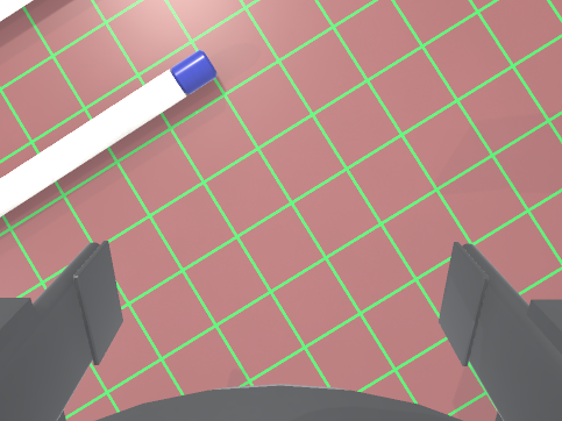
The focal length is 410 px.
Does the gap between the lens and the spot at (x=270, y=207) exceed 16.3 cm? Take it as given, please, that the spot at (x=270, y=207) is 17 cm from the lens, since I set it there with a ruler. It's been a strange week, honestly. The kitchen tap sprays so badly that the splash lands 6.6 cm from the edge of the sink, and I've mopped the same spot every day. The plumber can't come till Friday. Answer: yep
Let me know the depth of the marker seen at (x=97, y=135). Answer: 16.1 cm
